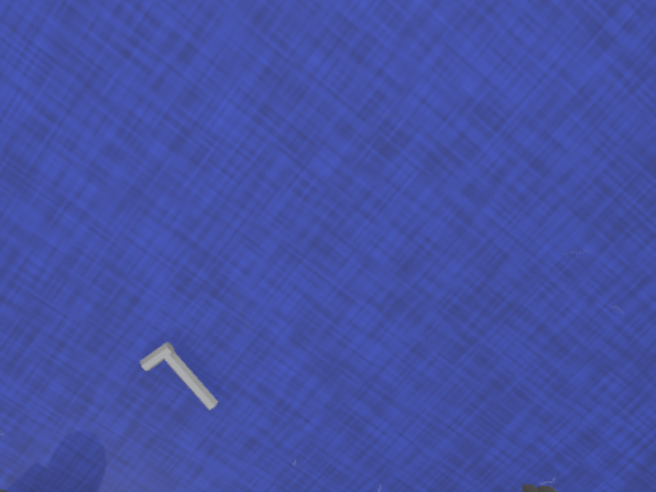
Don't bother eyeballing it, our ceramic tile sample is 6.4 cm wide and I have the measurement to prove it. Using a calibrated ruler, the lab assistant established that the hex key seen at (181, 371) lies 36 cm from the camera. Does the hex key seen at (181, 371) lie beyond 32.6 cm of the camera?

Yep.

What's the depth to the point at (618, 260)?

37.2 cm.

